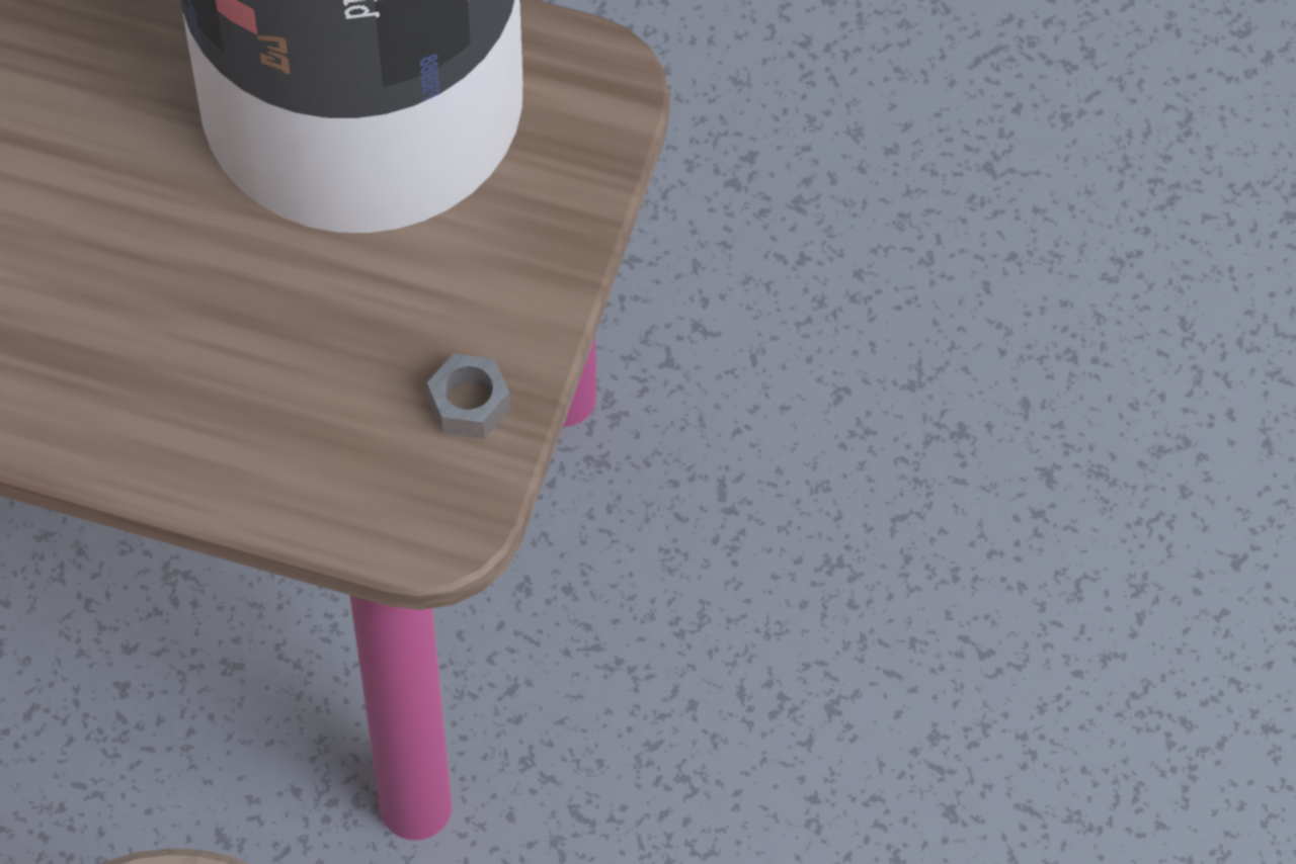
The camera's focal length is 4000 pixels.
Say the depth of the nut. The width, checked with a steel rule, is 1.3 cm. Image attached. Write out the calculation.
Physical size ≈ 1.3 cm (given)
Opposite edges: (428, 391), (510, 401)
Size in the image = √((510 − 428)² + (401 − 391)²) = 83 px
Depth = focal length × physical size / size in the image = 4000 × 1.3 / 83 = 62.7 cm
